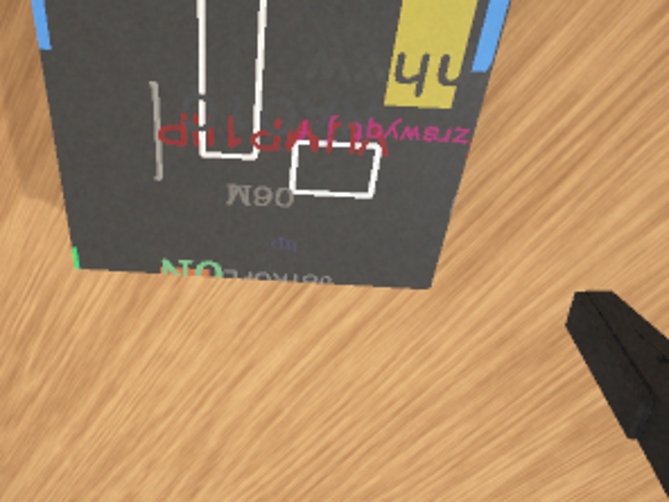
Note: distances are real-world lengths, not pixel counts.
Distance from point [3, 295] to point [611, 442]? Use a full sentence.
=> A string stretched from point [611, 442] to point [3, 295] would measure 28.7 cm.
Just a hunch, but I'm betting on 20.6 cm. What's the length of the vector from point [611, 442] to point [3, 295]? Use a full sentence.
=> The direct distance between point [611, 442] and point [3, 295] works out to 28.7 cm.
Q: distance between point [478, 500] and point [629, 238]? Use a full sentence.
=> The segment joining point [478, 500] and point [629, 238] has a length of 19.1 cm.
